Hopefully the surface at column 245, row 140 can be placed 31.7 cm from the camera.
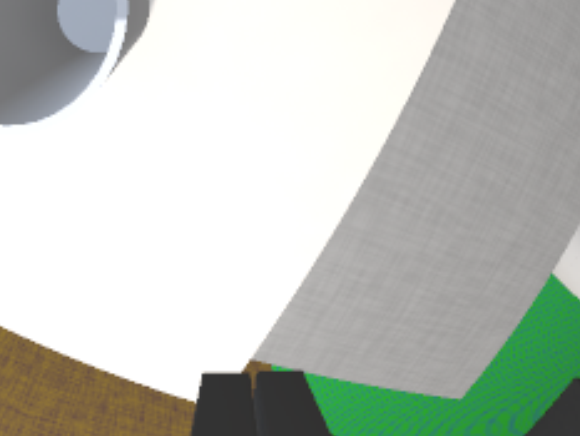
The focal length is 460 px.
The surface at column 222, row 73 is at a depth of 22.1 cm.
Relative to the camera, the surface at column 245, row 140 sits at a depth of 23.8 cm.
